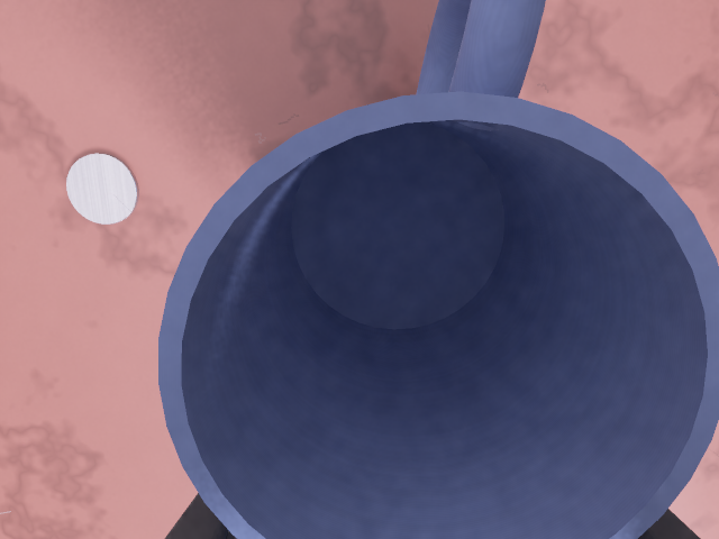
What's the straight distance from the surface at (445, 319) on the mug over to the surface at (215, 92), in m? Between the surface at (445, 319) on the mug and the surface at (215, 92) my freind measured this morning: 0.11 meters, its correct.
0.11
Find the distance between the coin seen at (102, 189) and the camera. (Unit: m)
0.18
